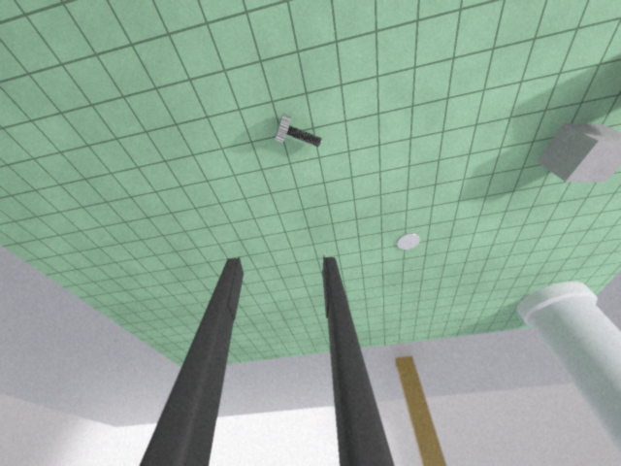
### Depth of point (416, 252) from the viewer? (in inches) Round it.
Along the camera's viewing axis, point (416, 252) is 12 inches out.

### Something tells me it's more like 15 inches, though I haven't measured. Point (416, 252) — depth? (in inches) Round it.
Point (416, 252) has a depth from the camera of 12 inches.

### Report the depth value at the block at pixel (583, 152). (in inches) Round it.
The distance from the camera to the block at pixel (583, 152) is 8 inches.

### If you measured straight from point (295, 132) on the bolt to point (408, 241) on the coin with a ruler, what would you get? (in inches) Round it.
In the real scene, point (295, 132) on the bolt and point (408, 241) on the coin are separated by 7 inches, point to point.

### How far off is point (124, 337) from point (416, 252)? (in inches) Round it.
A straight line from point (416, 252) to point (124, 337) would be 109 inches long.

